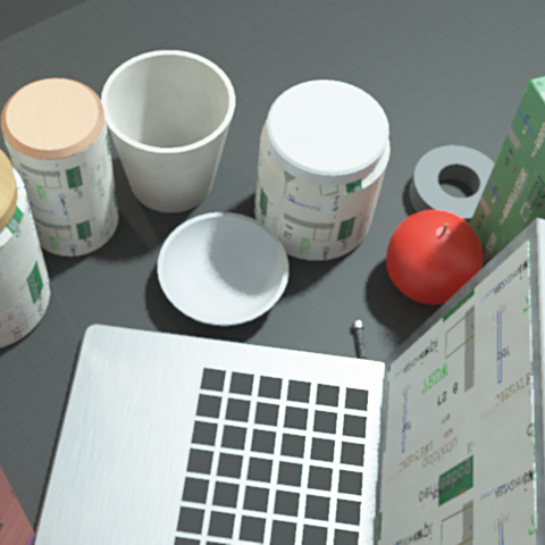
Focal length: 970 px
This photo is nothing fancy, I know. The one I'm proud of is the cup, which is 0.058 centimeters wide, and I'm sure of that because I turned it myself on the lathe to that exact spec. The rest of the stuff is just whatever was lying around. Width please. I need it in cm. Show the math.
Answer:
0.058 centimeters can't be right, so I'll go by the picture.
Depth ≈ 66.8 cm
Opposite edges: (117, 150), (233, 106)
Size in pixels = sqrt((233 - 117)^2 + (150 - 106)^2) = 124 px
Actual size = depth * size in pixels / focal length = 66.8 * 124 / 970 = 8.5 cm
